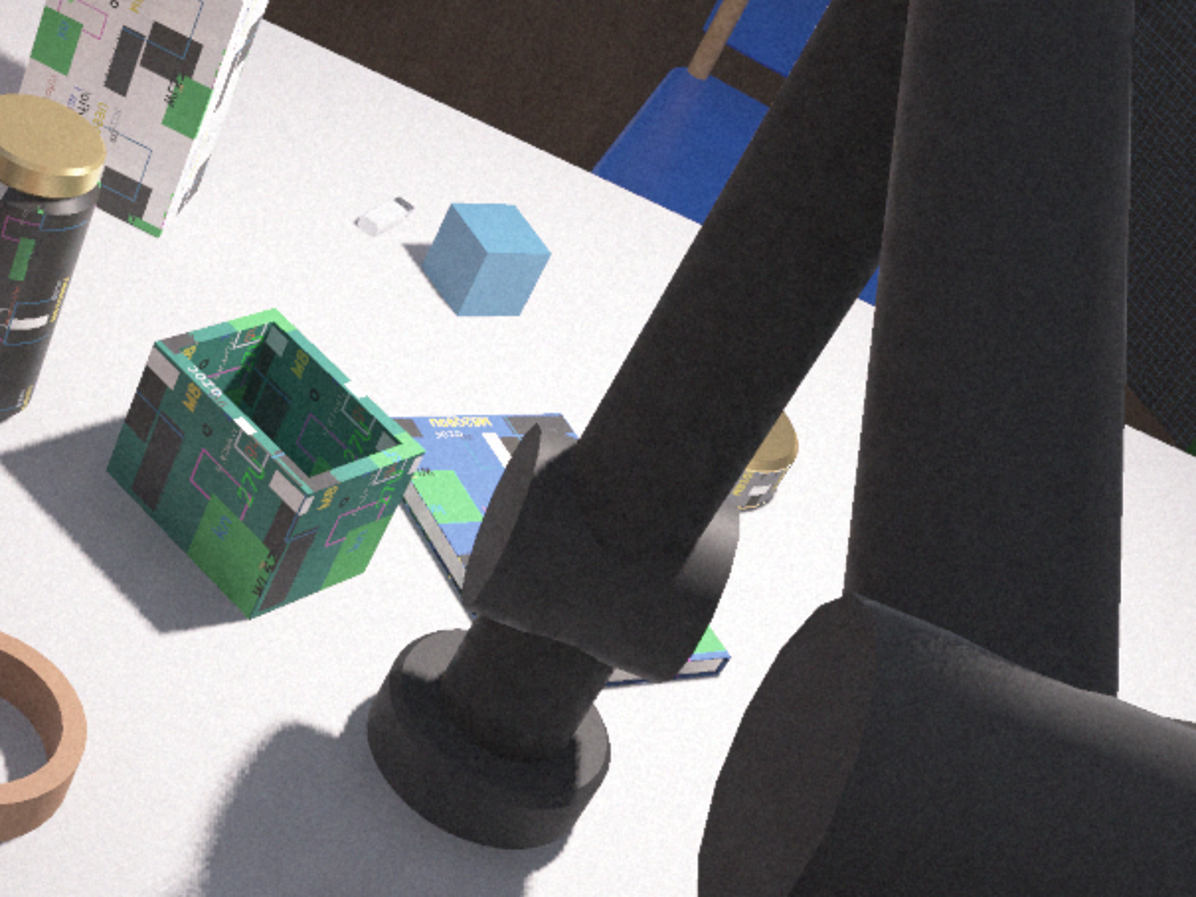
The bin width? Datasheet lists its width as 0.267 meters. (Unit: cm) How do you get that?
True size ~ 26.7 cm (as stated)
There's nothing to calculate: the width is 26.7 cm.
